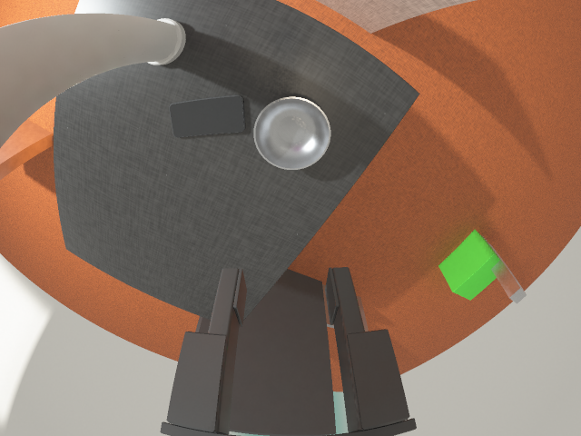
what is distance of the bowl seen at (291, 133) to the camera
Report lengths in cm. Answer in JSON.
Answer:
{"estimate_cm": 40.9}
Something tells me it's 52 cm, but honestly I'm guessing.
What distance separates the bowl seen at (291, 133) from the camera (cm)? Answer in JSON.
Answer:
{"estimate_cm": 40.9}
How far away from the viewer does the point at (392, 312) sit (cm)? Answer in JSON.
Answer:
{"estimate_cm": 229.9}
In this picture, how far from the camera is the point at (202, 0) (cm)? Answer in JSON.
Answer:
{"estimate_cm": 26.1}
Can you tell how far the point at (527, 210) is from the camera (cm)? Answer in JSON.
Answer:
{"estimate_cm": 150.4}
